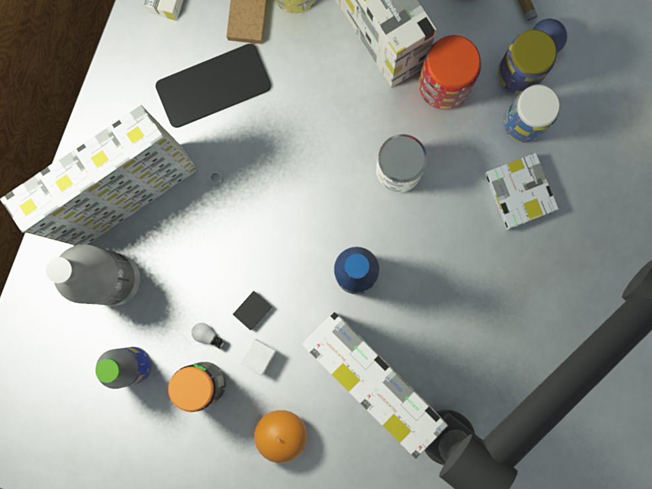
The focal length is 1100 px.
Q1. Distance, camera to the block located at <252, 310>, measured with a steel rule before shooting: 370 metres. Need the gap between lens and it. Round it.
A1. About 1.6 metres, going by the photo. Is 370 metres a typo?

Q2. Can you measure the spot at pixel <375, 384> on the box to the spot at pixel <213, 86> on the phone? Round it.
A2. 0.5 metres.

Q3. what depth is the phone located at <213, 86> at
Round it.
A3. 1.6 metres.

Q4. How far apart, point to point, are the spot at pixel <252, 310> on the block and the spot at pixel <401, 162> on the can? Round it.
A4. 0.3 metres.

